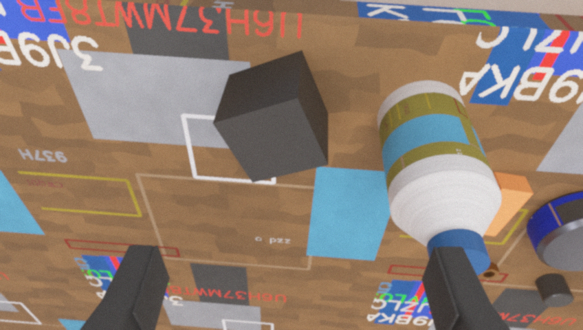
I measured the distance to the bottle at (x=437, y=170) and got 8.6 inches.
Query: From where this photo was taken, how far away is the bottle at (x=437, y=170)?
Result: 8.6 inches
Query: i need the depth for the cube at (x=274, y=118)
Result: 9.5 inches
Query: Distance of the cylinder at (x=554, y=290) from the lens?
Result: 16.8 inches
